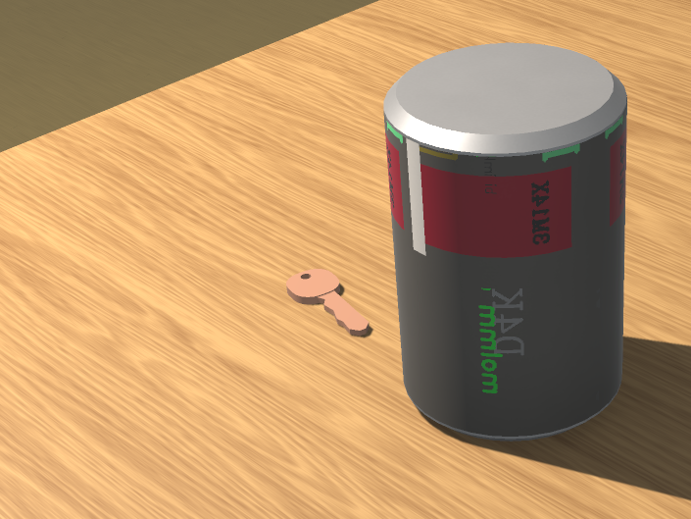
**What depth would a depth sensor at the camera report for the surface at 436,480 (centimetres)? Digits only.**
48.3

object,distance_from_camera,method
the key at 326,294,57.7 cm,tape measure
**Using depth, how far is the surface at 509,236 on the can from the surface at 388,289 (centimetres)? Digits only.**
13.4

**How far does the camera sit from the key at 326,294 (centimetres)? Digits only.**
57.7

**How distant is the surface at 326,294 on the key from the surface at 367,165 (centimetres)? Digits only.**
10.9

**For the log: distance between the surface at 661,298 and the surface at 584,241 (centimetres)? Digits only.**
11.2

